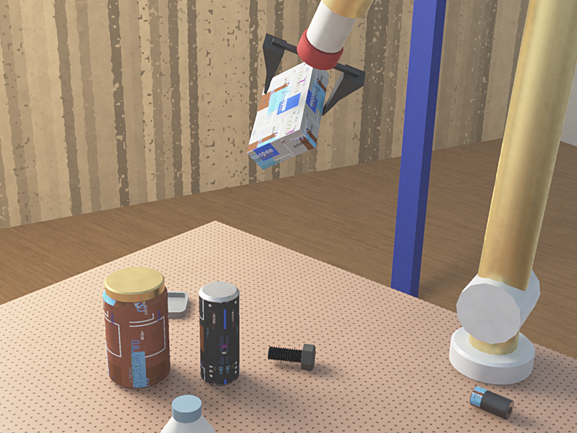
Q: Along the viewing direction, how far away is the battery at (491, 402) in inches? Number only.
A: 40.6
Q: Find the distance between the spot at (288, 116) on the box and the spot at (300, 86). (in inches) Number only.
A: 2.5
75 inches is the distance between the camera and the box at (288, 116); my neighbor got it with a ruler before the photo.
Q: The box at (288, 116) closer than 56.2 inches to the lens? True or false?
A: False
